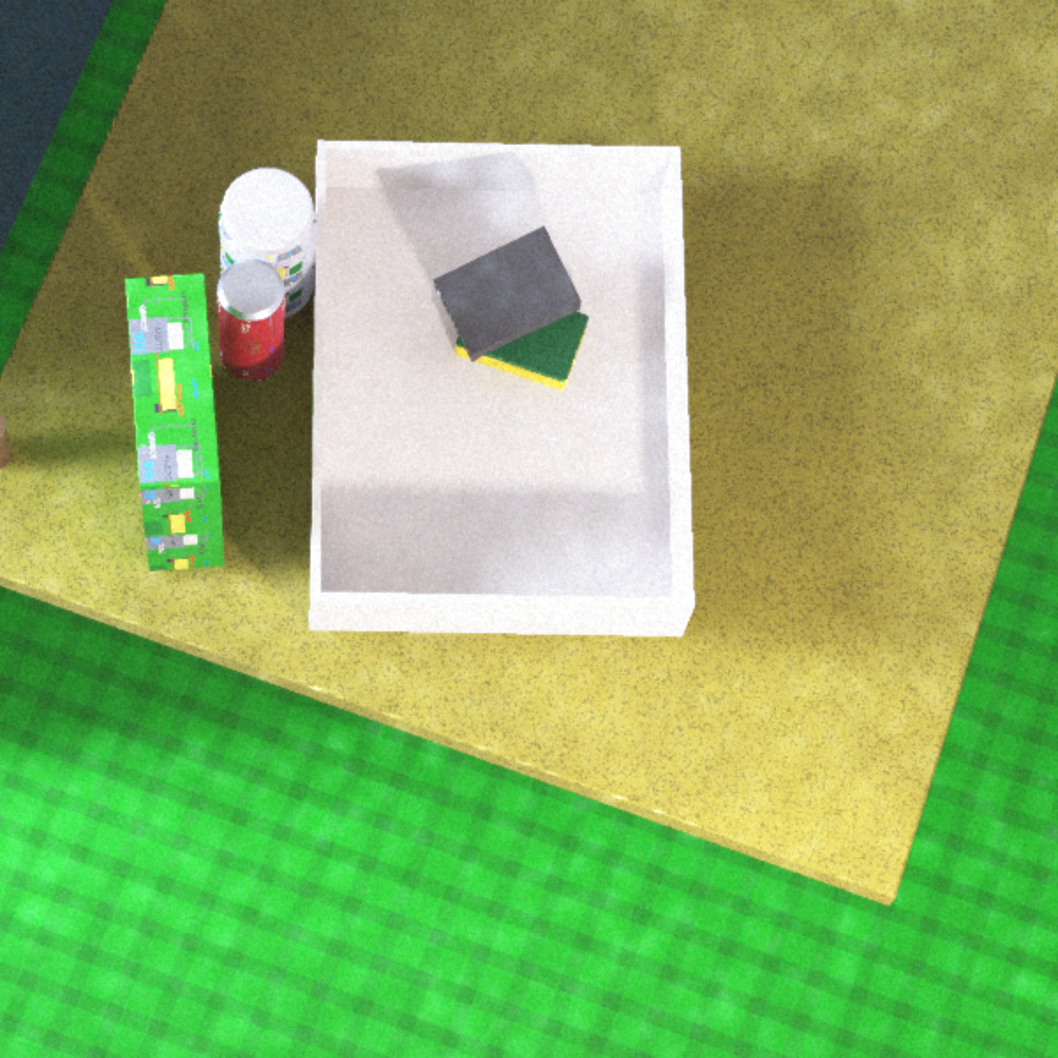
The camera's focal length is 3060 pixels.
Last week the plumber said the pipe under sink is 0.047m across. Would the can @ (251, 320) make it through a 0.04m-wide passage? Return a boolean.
False
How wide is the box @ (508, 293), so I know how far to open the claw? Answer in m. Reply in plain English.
0.07m wide.
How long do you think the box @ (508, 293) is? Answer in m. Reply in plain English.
Probably 0.1m.
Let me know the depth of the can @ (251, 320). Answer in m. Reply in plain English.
The depth is 2.41m.
